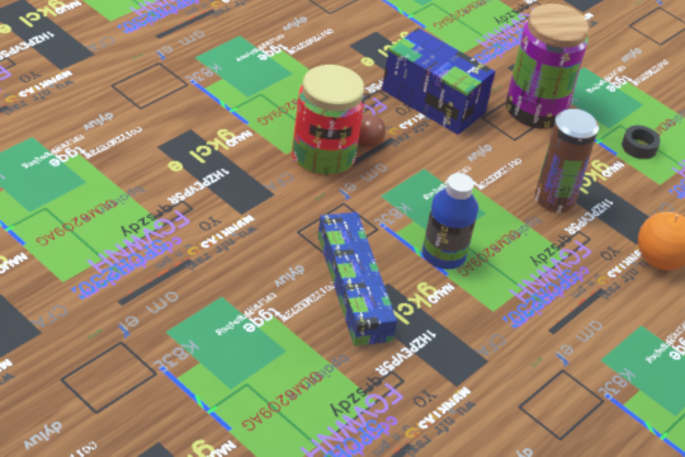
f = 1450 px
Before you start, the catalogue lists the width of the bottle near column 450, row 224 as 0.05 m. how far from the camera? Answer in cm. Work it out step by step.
True span = 5.0 cm (given)
Edge pixels: (428, 215), (473, 226)
Span in the image = sqrt((473 - 428)^2 + (226 - 215)^2) = 46 px
Distance = focal length * true span / span in the image = 1450 * 5.0 / 46 = 157.6 cm
